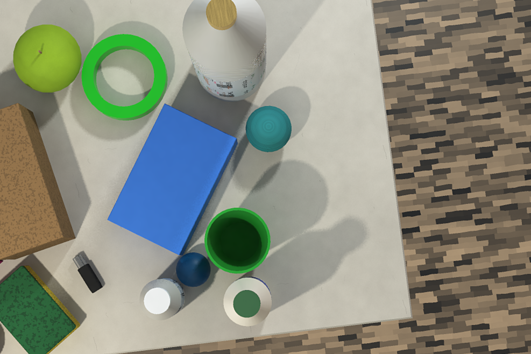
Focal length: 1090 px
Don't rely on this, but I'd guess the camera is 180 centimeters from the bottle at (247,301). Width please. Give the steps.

Distance ≈ 123.4 cm
Edge pixels: (223, 301), (271, 301)
Apparent size = 271 − 223 = 48 px
Actual size = distance × apparent size ÷ focal length = 123.4 × 48 ÷ 1090 = 5.4 cm
